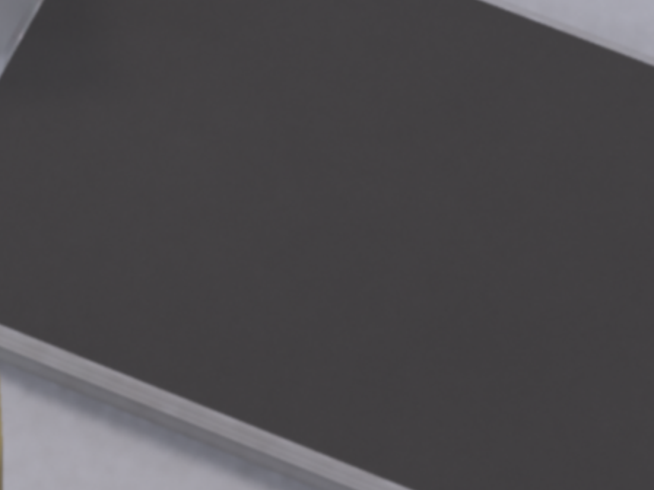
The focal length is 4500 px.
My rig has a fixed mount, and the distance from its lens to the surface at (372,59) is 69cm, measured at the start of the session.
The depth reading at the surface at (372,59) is 69cm.
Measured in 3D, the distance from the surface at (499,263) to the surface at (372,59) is 4cm.
